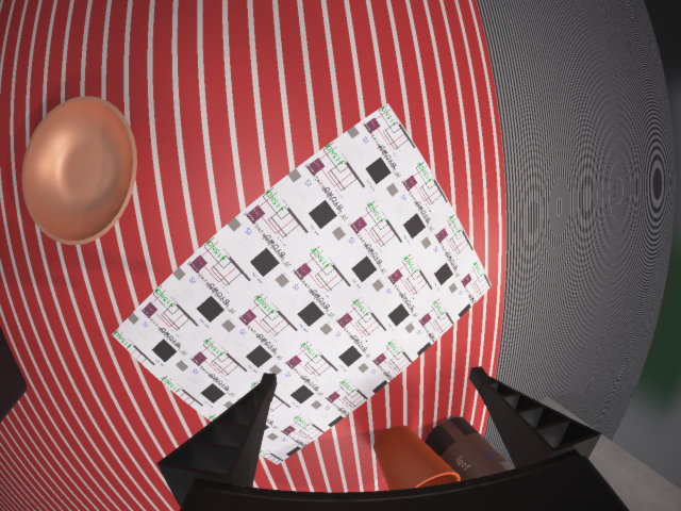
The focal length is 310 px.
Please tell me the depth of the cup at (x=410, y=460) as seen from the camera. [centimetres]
~25.1 cm
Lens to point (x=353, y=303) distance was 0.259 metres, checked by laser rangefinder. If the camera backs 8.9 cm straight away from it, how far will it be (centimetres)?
34.8 cm
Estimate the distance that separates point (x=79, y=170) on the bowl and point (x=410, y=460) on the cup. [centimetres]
~37.4 cm
